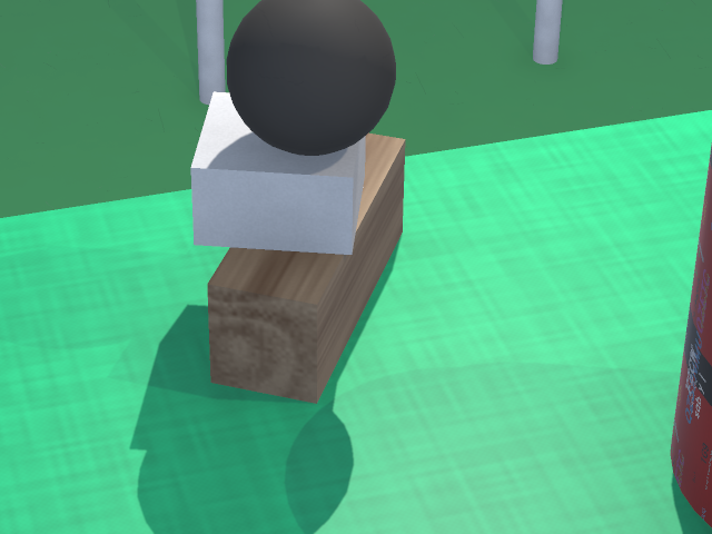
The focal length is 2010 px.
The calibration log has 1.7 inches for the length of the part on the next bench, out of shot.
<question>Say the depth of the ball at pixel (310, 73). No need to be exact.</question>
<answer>Around 19 inches</answer>
